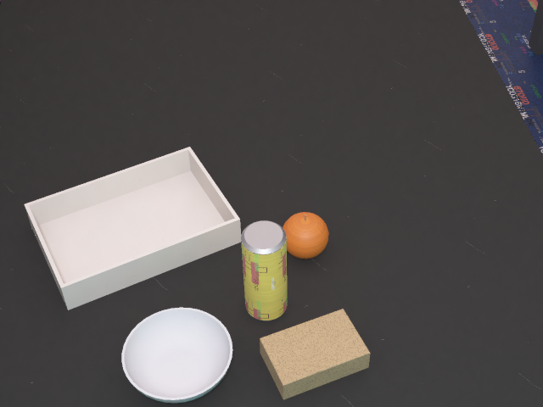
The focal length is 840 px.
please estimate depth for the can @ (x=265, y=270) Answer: about 97.3 centimeters
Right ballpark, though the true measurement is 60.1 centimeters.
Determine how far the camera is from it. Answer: 60.1 centimeters
